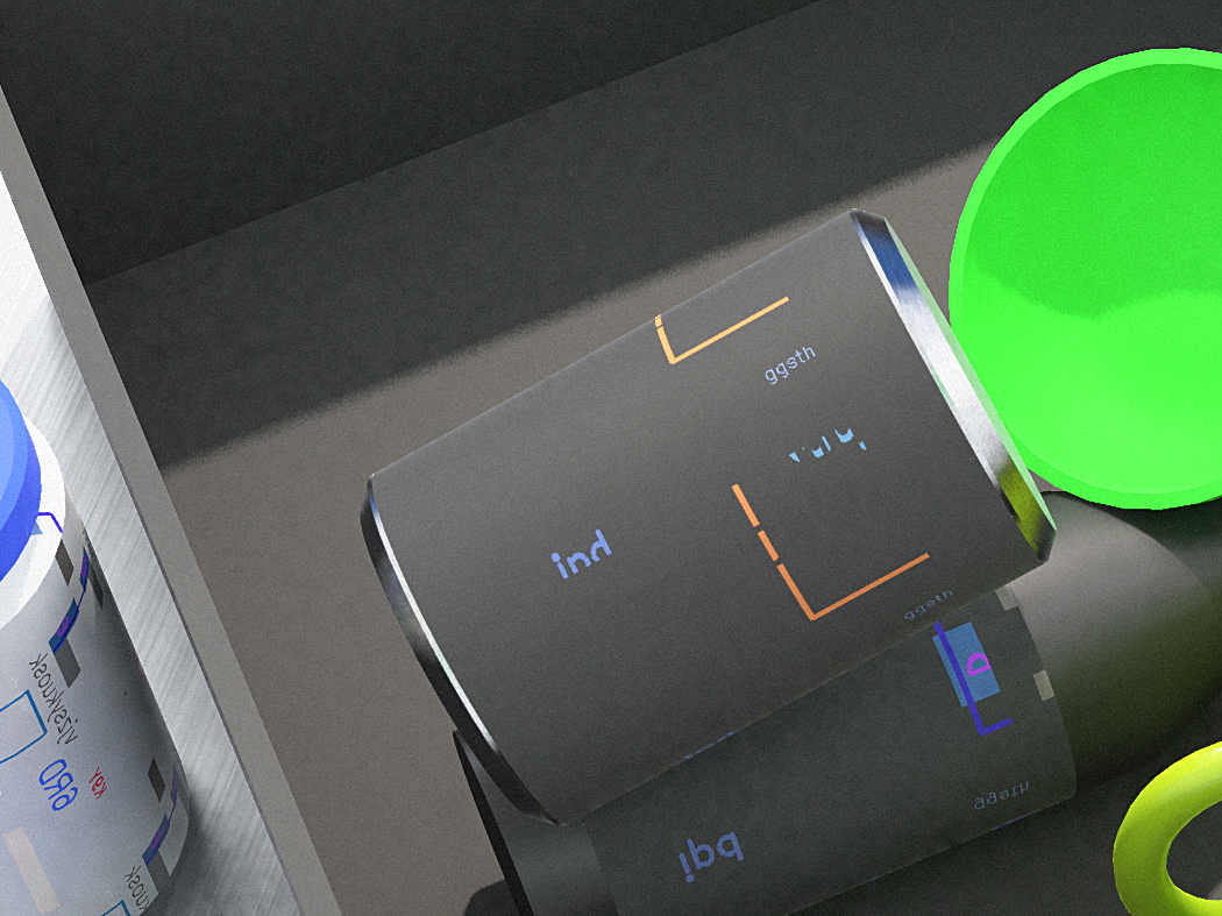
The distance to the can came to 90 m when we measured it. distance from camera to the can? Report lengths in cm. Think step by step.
90 m can't be right, so I'll go by the picture.
Actual size ≈ 7.3 cm
Edges: (603, 346), (796, 698)
Size in pixels = √((796 − 603)² + (698 − 346)²) = 401 px
Focal length ≈ 4930 px
Depth = focal length × actual size ÷ size in pixels = 4930 × 7.3 ÷ 401 = 89.7 cm
